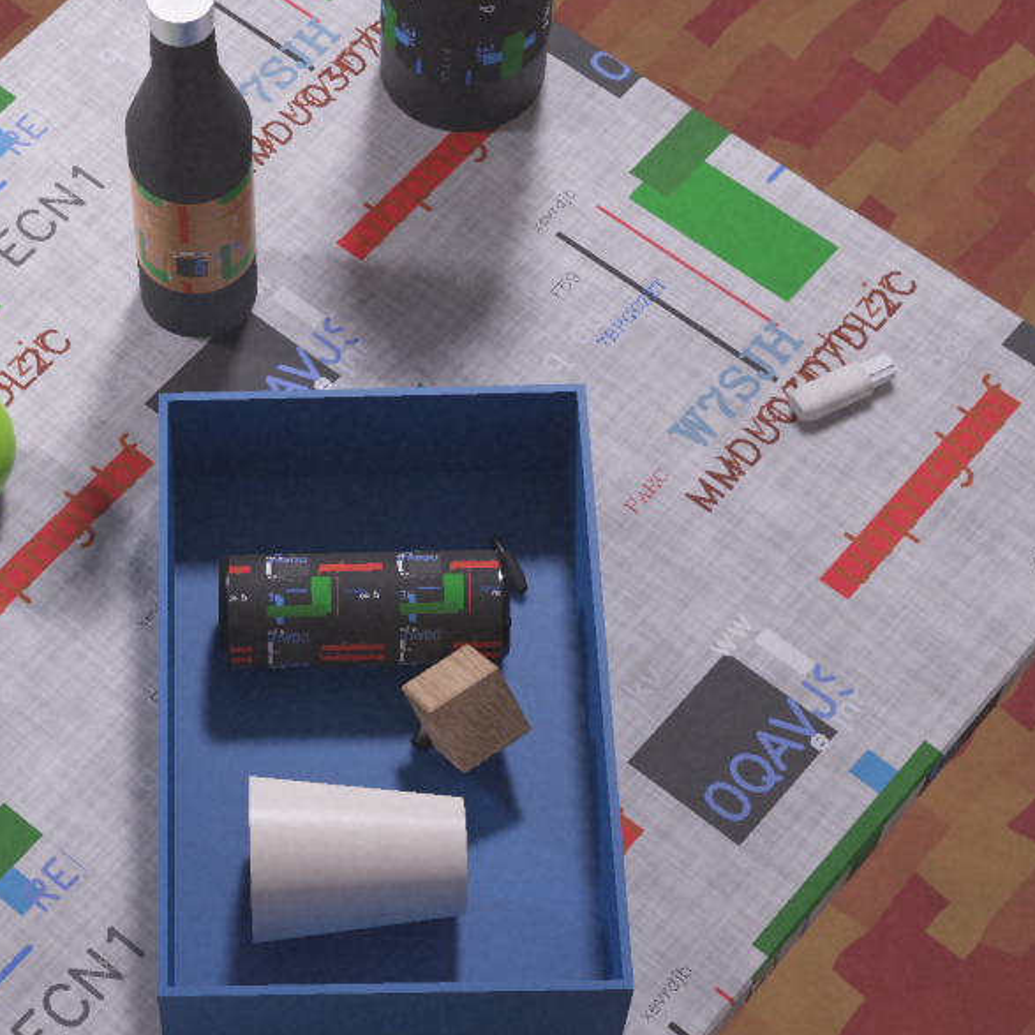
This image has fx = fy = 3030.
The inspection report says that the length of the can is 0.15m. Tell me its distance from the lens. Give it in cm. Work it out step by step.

True span = 15.0 cm (as stated)
Edge pixels: (218, 612), (509, 606)
Span in pixels = sqrt((509 - 218)^2 + (612 - 606)^2) = 291 px
Distance from the camera = focal length * true span / span in pixels = 3030 * 15.0 / 291 = 156.2 cm
